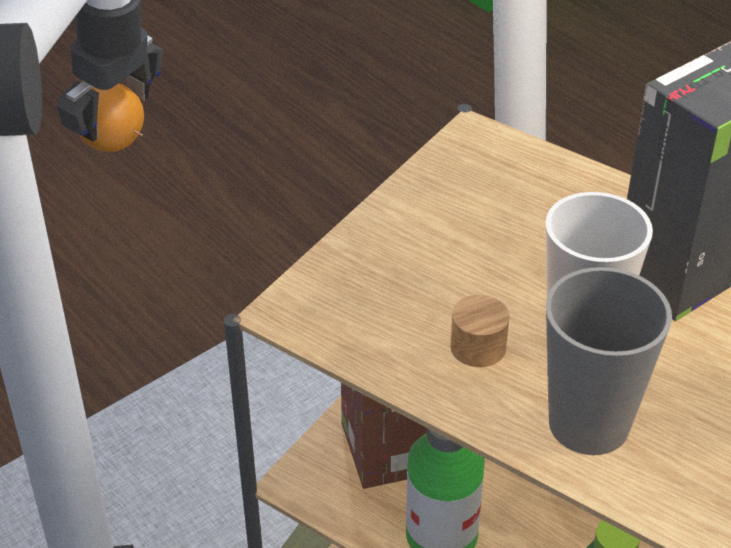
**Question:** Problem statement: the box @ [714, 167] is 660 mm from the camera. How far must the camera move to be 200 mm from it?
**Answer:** 460 mm

